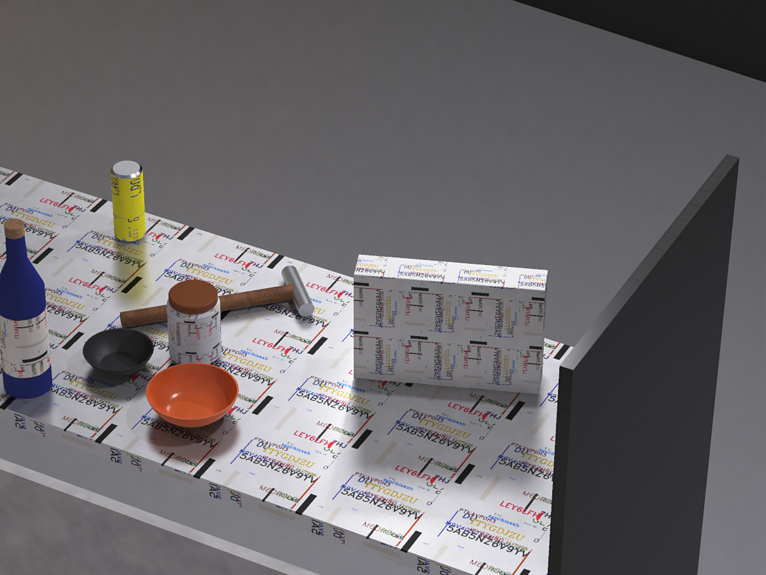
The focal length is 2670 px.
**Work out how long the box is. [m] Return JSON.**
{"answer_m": 0.29}

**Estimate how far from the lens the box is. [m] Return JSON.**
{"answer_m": 4.1}

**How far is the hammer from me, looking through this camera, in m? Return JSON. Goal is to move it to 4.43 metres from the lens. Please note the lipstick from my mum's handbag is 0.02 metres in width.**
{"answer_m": 4.31}

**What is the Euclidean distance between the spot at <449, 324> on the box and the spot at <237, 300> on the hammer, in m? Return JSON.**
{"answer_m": 0.4}

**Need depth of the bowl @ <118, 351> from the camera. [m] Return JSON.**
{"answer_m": 4.23}

